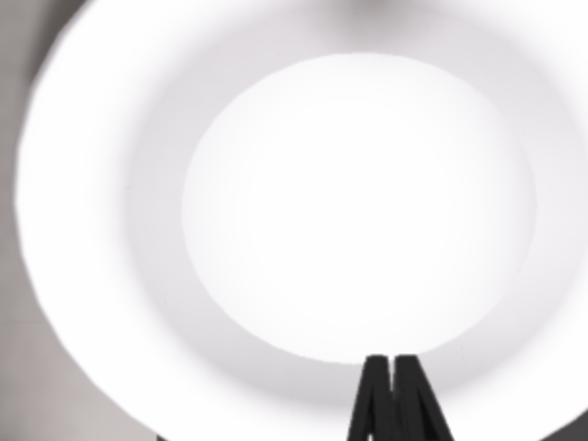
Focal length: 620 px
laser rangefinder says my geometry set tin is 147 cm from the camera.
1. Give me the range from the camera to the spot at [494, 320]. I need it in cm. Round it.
22 cm
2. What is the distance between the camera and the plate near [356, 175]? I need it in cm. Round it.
19 cm
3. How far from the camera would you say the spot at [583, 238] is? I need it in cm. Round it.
19 cm
